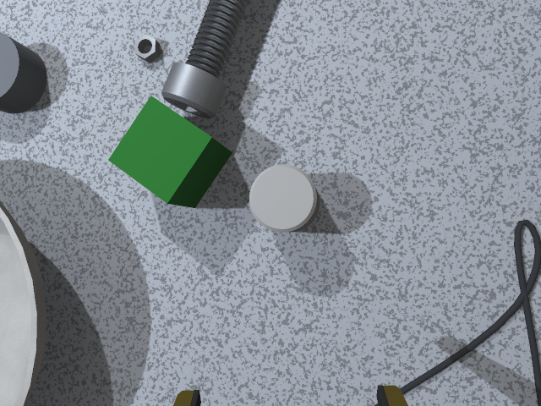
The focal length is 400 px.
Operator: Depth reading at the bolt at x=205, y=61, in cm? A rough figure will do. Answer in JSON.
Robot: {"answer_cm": 21}
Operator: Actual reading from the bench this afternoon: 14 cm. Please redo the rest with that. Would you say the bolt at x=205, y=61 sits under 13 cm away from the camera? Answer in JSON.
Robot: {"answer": false}
